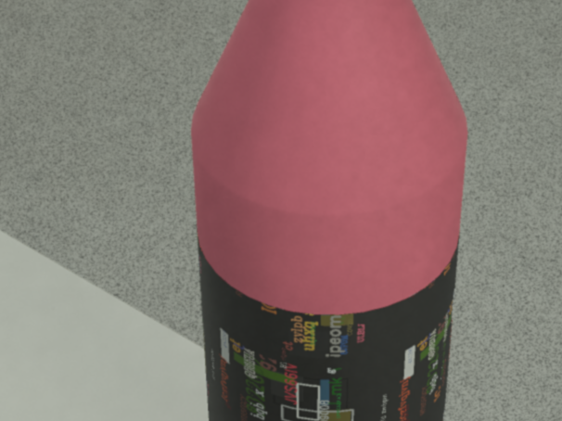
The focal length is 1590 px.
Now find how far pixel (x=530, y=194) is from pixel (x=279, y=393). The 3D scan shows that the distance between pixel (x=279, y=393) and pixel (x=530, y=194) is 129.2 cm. 129.2 cm
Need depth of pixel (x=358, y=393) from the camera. 42.5 cm.
